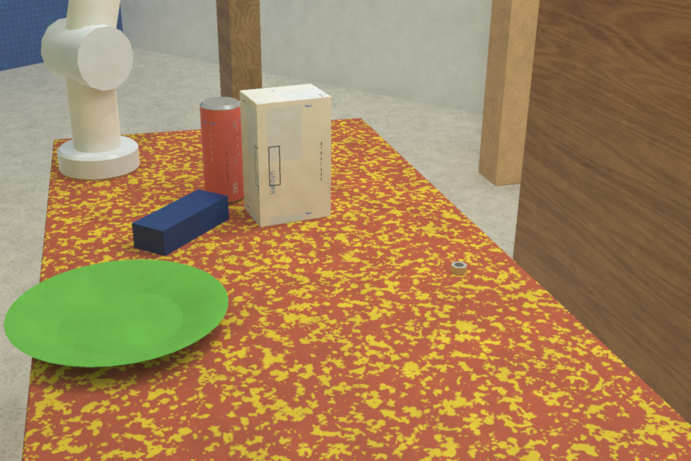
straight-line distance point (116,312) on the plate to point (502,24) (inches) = 89
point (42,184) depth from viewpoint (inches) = 117
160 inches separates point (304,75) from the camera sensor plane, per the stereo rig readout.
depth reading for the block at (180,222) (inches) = 35
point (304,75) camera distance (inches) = 160
